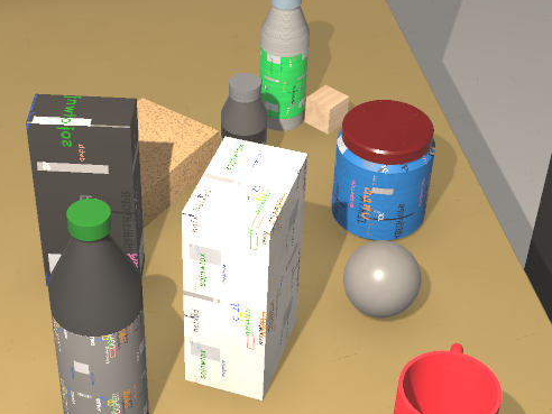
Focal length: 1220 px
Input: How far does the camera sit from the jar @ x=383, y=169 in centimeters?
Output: Approx. 107.1cm
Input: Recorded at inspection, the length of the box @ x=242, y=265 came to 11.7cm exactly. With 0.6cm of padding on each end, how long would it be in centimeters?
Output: 12.9cm
